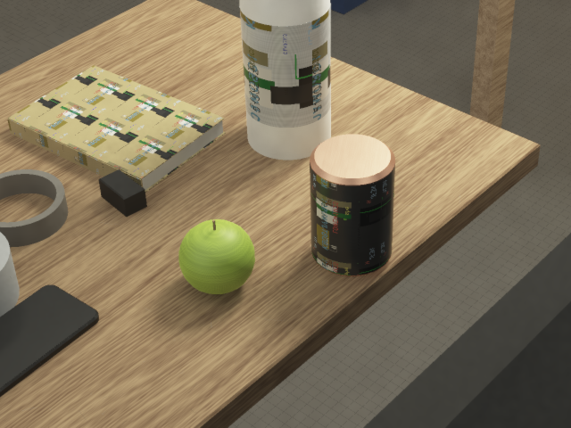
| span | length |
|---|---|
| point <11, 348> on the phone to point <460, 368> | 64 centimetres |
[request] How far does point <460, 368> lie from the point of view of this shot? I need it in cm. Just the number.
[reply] 38.4
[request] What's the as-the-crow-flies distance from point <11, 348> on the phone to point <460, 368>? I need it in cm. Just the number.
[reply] 64
